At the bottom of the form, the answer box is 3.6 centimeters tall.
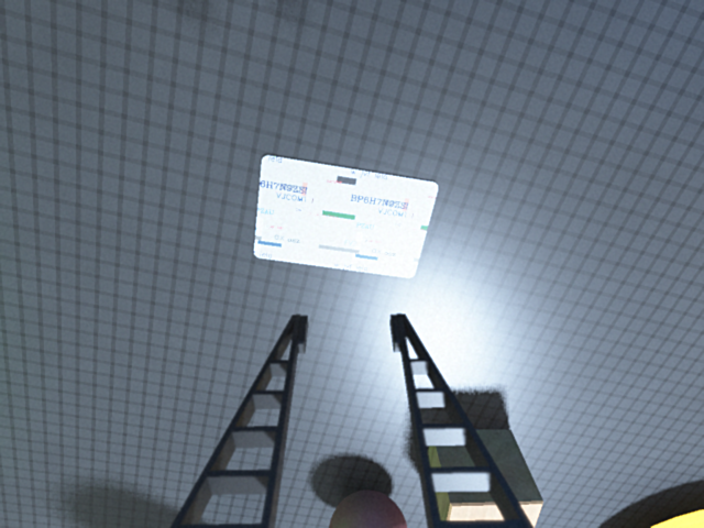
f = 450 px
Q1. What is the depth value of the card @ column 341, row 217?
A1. ~22 centimeters

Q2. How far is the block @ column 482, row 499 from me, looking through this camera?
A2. ~25 centimeters

